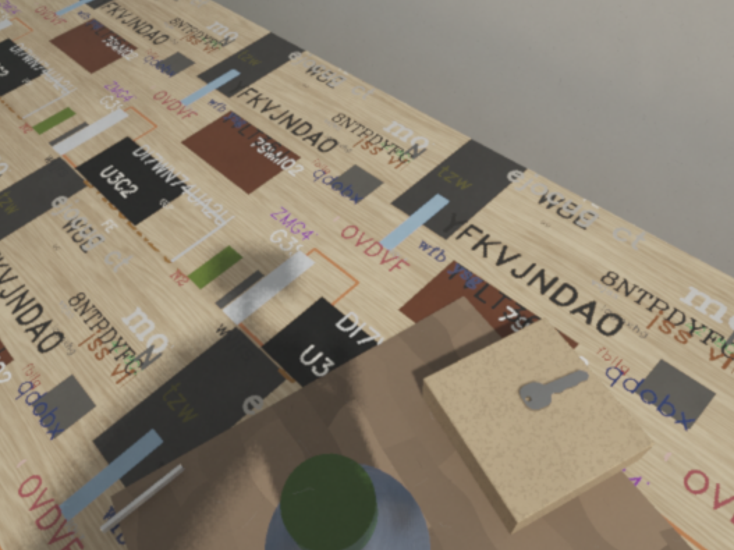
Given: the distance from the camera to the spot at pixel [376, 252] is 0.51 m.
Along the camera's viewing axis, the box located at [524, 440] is 0.366 m out.
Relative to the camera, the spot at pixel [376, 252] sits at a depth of 0.51 m.
